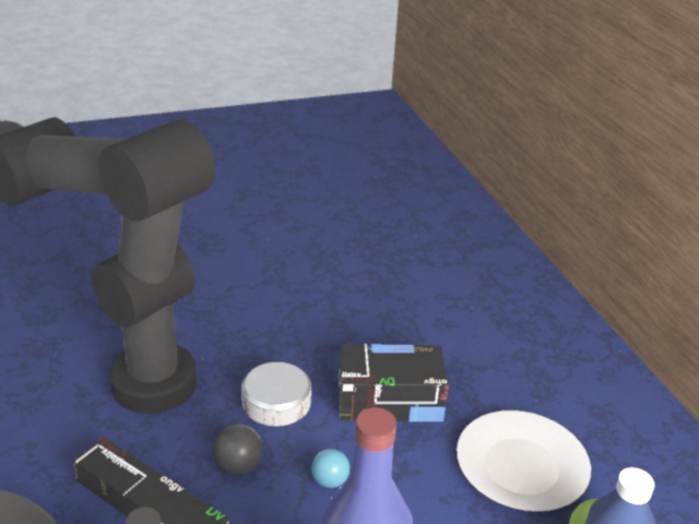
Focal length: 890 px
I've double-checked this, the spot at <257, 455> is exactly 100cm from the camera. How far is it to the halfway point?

50cm

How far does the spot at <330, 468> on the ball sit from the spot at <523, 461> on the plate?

24cm

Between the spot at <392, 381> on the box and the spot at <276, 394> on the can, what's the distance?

14cm

